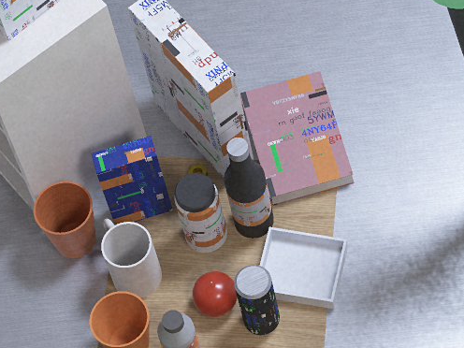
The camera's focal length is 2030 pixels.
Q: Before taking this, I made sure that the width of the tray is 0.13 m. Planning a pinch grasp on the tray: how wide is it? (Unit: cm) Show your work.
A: True span: about 13.0 cm (as stated)
Answer: 13.0 cm
